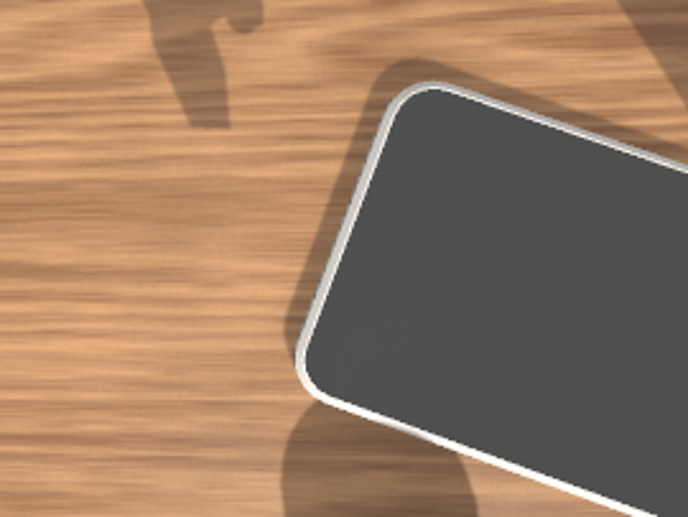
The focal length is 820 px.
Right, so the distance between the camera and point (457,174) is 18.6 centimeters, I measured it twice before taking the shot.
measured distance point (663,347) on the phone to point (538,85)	6.3 centimeters
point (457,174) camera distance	18.6 centimeters
